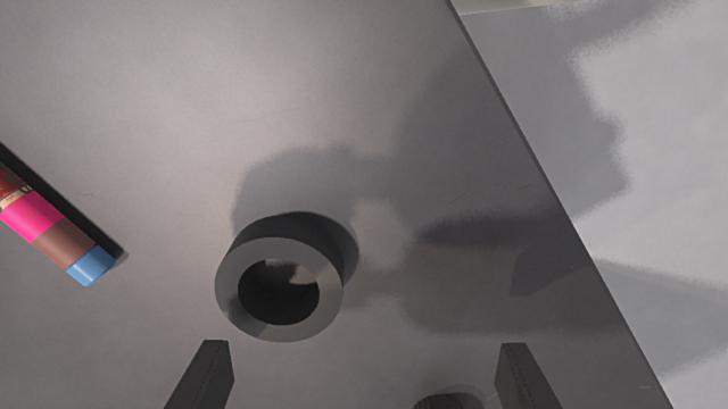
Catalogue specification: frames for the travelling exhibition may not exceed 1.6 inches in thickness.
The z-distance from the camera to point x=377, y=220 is 6.5 inches.
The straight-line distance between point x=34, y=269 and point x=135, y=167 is 2.8 inches.
